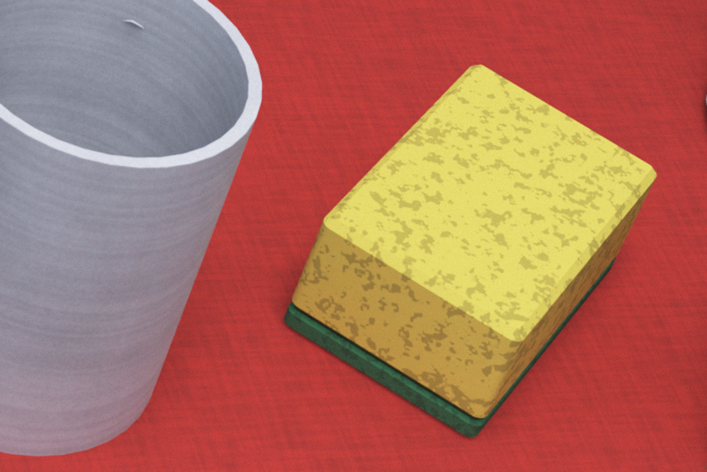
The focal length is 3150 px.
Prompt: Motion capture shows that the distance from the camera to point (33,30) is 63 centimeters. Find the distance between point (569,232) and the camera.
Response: approx. 68.2 centimeters

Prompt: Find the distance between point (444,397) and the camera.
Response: approx. 67 centimeters

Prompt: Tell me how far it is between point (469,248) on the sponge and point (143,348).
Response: approx. 8.2 centimeters

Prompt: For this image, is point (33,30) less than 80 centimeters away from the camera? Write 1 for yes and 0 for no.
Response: 1

